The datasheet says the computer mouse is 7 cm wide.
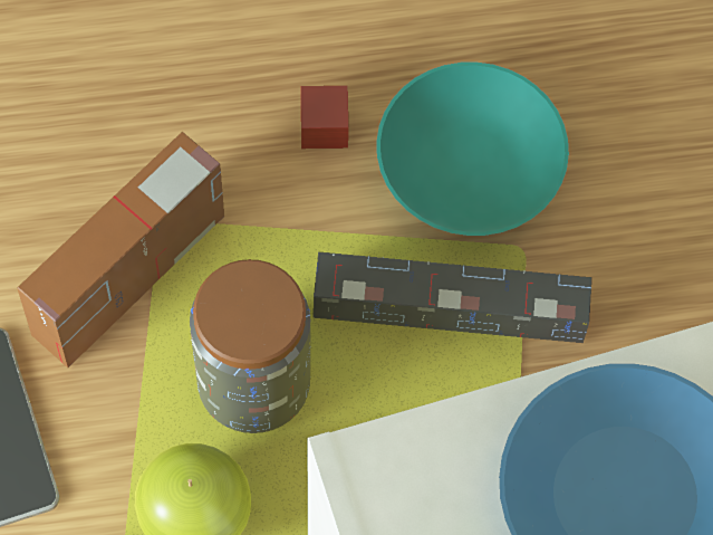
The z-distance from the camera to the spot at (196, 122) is 180 cm.
